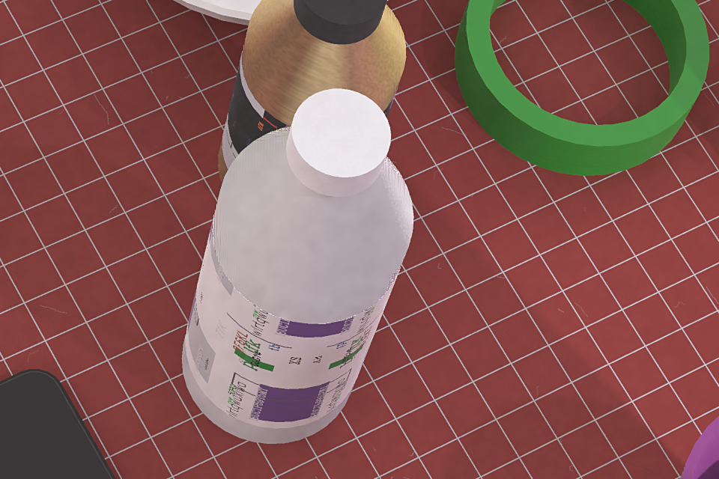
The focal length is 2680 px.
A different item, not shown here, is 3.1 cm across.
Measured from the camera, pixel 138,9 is 101.1 cm away.
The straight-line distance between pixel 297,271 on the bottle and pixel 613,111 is 23.5 cm.
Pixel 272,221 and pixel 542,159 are 20.5 cm apart.
